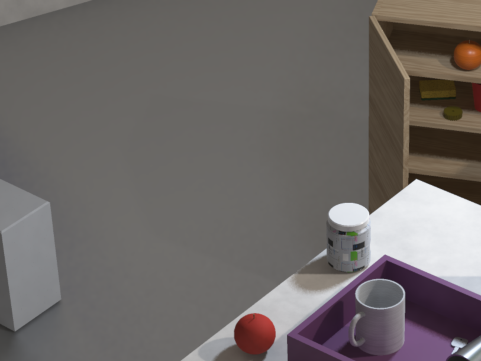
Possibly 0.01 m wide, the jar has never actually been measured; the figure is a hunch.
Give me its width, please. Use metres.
0.08m
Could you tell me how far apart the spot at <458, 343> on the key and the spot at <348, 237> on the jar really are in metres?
0.31m
